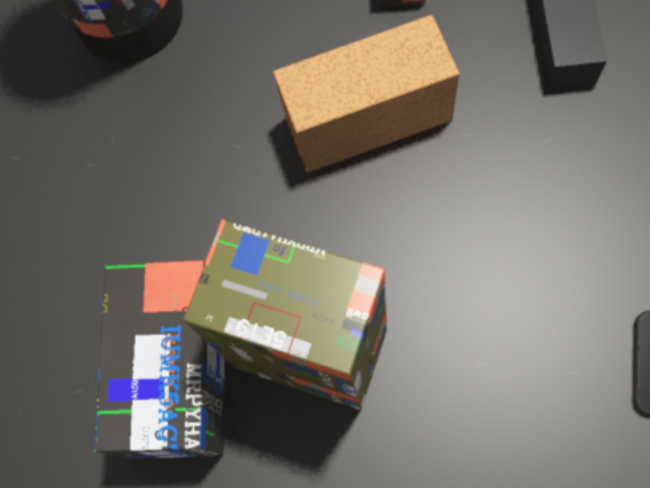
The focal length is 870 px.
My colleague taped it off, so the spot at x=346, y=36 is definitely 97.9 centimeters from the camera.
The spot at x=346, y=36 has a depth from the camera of 97.9 centimeters.
